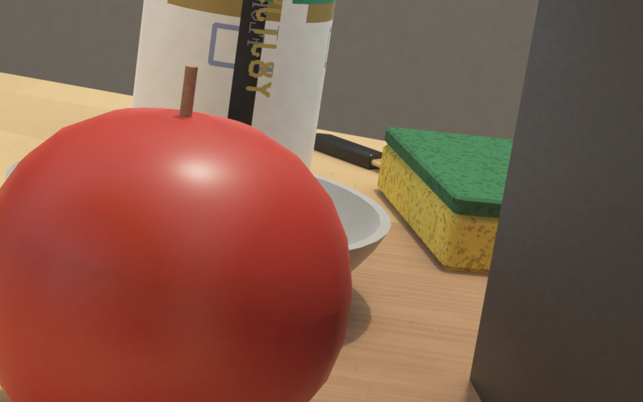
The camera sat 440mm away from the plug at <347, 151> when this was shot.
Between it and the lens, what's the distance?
The distance between the lens and the plug at <347, 151> is 440mm.
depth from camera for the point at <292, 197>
Along the camera's viewing axis, the point at <292, 197> is 206mm out.
